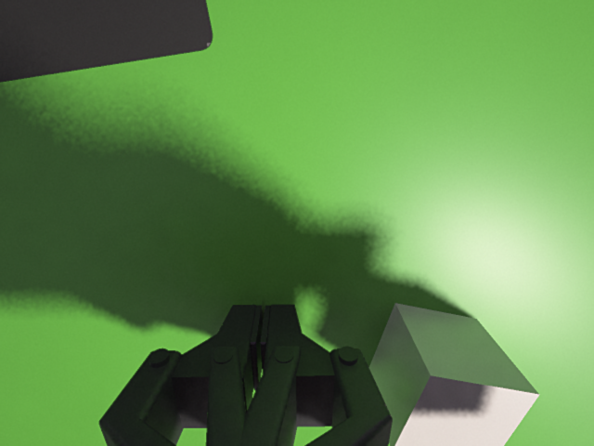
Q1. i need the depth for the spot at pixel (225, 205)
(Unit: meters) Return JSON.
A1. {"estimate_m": 0.084}

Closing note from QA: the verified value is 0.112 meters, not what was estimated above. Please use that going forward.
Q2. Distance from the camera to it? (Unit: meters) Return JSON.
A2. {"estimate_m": 0.112}

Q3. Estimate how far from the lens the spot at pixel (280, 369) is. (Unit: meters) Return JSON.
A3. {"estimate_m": 0.092}

